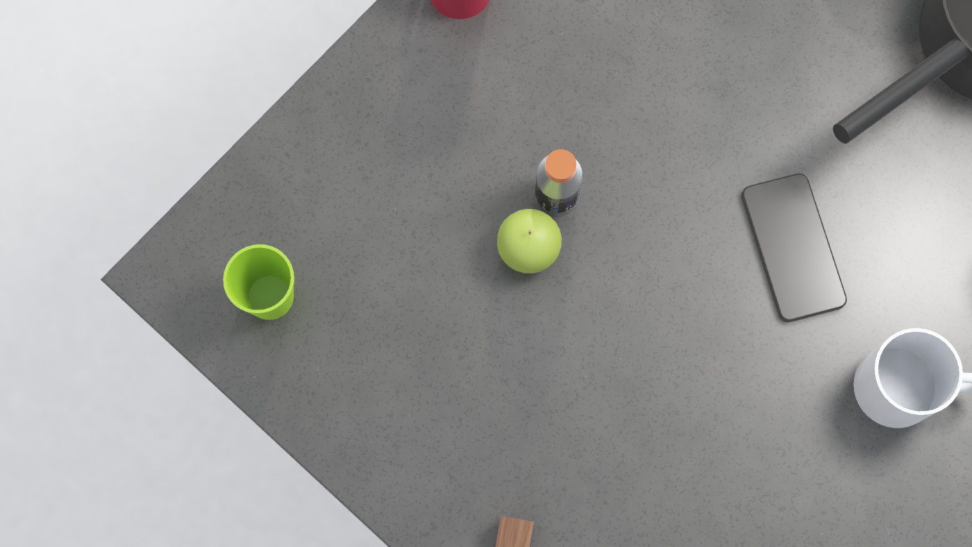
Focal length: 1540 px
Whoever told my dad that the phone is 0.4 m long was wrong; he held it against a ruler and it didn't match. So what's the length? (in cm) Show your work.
Depth ≈ 156.6 cm
Endpoints: (772, 179), (815, 315)
Size in the image = √((815 − 772)² + (315 − 179)²) = 143 px
True size = depth × size in the image ÷ focal length = 156.6 × 143 ÷ 1540 = 14.5 cm
